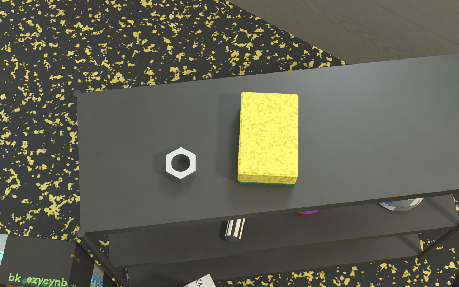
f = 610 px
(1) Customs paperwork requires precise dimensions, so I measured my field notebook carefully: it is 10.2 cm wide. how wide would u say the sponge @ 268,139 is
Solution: 6.3 cm
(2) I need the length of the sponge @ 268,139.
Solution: 10.1 cm
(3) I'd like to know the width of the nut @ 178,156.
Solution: 3.2 cm
